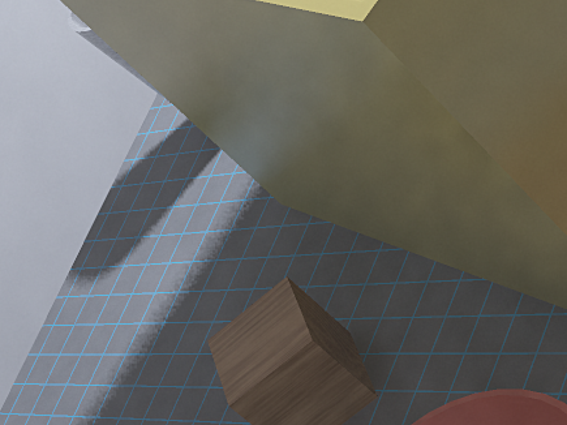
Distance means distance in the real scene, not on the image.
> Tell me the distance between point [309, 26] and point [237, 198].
0.359 meters
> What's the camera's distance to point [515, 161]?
0.695 meters
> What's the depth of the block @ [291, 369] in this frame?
0.842 meters
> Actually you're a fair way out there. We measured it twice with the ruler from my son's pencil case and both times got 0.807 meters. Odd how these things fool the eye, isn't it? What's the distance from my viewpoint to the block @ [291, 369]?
0.807 meters
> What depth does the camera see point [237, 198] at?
0.996 meters
